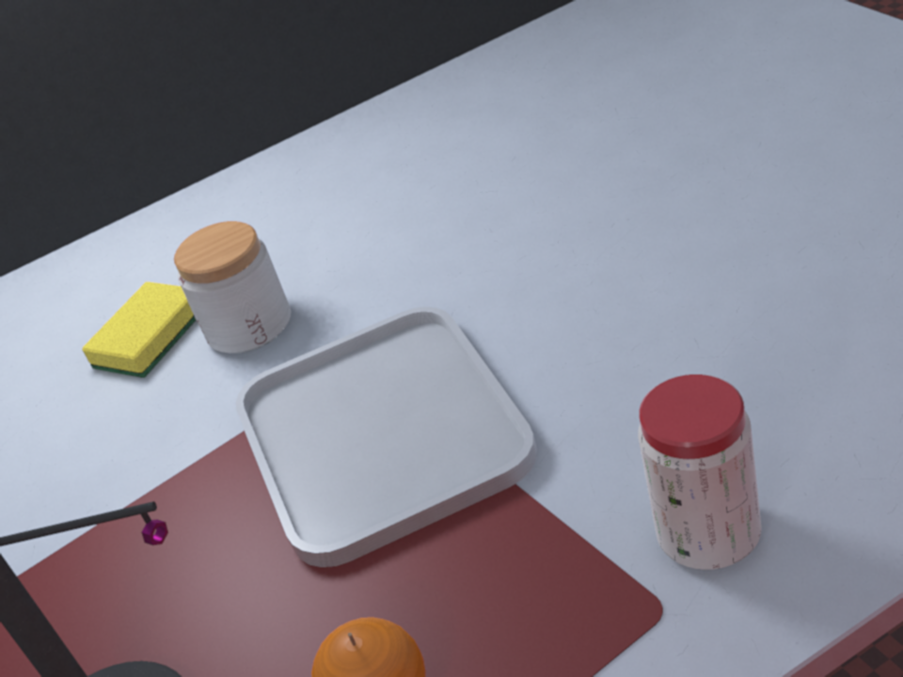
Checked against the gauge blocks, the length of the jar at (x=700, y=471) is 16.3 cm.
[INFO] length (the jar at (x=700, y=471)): 16.3 cm
